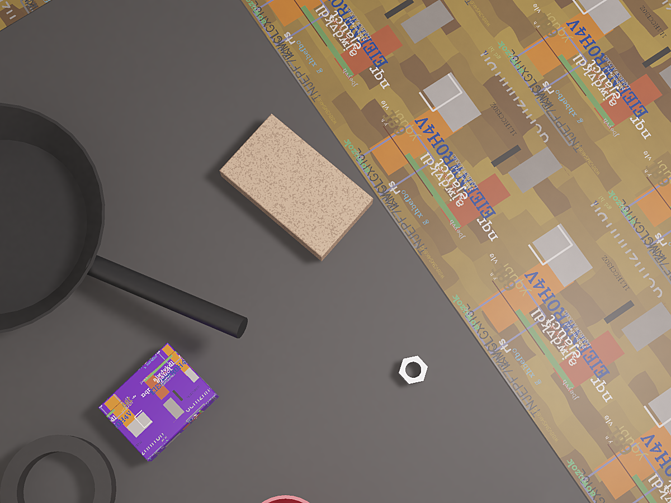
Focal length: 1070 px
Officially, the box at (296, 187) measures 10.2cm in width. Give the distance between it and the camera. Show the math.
Physical size ≈ 10.2 cm (as stated)
Endpoints: (270, 217), (322, 156)
Size in the image = √((322 − 270)² + (217 − 156)²) = 80 px
Distance from the camera = focal length × physical size ÷ size in the image = 1070 × 10.2 ÷ 80 = 136.4 cm
